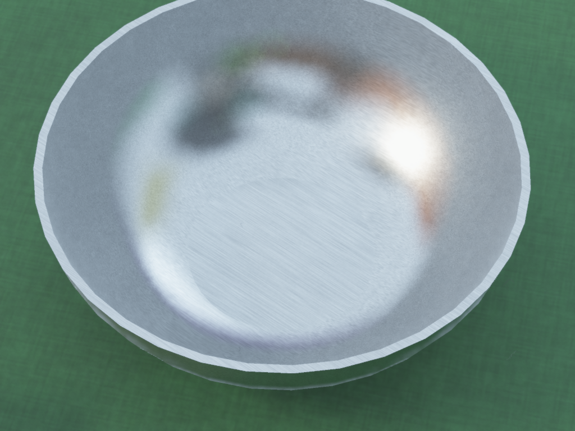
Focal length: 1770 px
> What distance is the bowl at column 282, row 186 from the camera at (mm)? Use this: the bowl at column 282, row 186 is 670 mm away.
670 mm.
